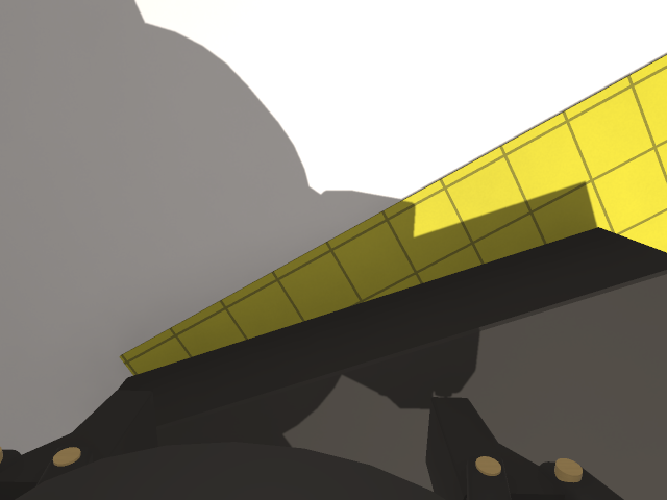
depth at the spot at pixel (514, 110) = 153 mm.
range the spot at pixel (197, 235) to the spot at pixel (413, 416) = 97 mm.
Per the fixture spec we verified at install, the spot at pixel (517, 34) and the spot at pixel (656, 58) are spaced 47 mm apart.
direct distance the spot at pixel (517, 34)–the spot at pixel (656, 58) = 47 mm.
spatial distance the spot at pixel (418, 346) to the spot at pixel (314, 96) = 88 mm.
